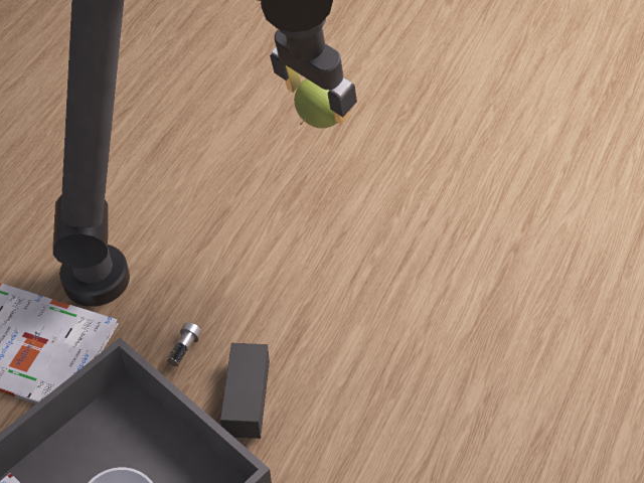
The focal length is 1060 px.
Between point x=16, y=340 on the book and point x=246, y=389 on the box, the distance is 0.4 metres.
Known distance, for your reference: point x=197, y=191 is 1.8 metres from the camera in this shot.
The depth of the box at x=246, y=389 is 1.5 metres.
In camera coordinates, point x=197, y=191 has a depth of 1.8 metres.
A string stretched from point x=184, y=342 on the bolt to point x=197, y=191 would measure 0.3 metres.
